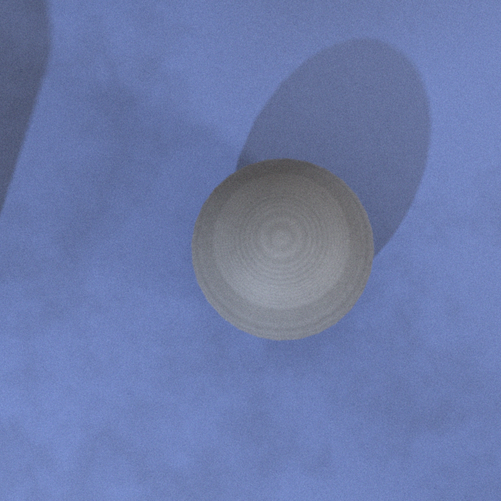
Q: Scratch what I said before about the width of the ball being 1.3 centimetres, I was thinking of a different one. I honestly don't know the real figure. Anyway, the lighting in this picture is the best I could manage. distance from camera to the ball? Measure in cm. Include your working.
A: Real size ≈ 5.2 cm
Opposite edges: (208, 197), (357, 301)
Size in the image = √((357 − 208)² + (301 − 197)²) = 182 px
Focal length ≈ 1240 px
Distance = focal length × real size ÷ size in the image = 1240 × 5.2 ÷ 182 = 35.4 cm
